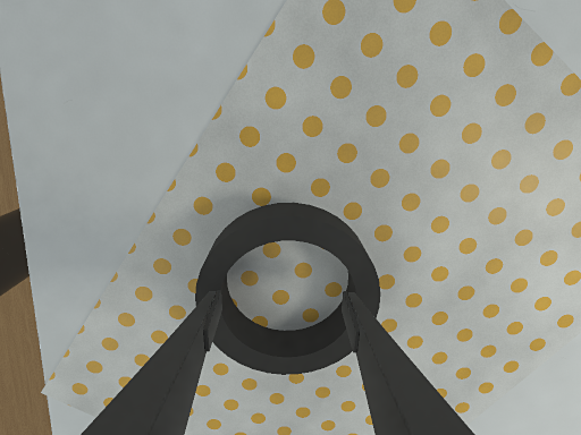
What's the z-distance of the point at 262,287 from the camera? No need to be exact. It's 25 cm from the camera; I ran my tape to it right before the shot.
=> That's 25 cm.
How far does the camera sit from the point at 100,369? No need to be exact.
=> It's 27 cm away.
